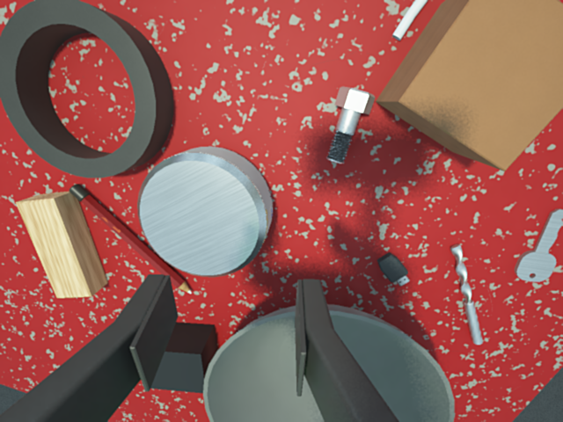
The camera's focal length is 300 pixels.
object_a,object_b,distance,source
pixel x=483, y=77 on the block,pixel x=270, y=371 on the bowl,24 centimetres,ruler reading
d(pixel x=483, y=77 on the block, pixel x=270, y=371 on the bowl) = 24 centimetres
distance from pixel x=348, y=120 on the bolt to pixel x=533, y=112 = 7.9 centimetres
